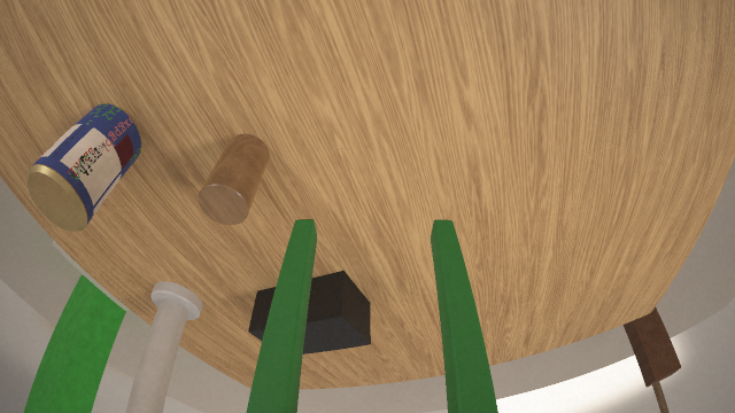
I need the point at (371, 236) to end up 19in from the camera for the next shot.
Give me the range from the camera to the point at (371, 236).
I'd estimate 14.5in.

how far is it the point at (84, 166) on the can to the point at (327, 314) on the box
~11.7in

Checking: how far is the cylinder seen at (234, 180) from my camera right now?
Its depth is about 9.1in.

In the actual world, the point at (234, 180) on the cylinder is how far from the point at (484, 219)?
Roughly 10.2in.

